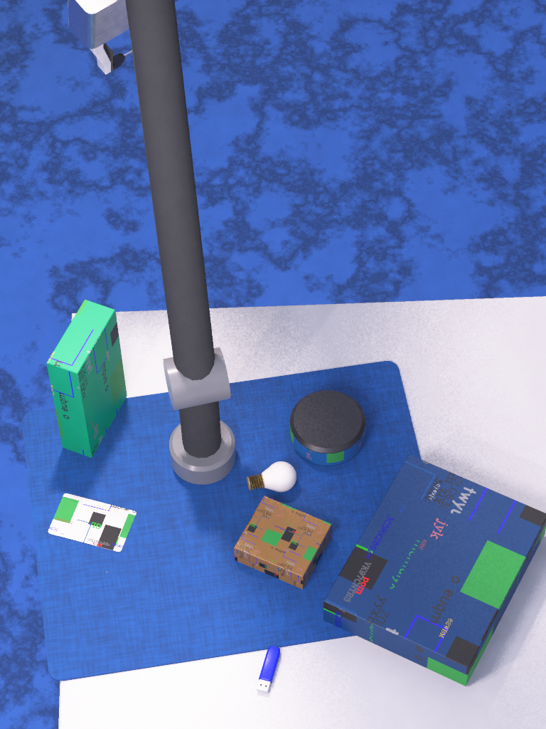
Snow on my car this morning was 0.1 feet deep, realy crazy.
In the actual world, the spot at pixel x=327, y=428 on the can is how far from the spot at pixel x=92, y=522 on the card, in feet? The Euclidean distance from the spot at pixel x=327, y=428 on the can to the spot at pixel x=92, y=522 on the card measures 0.9 feet.
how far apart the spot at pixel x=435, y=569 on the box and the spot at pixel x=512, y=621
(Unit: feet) Between the spot at pixel x=435, y=569 on the box and the spot at pixel x=512, y=621, the distance is 0.3 feet.
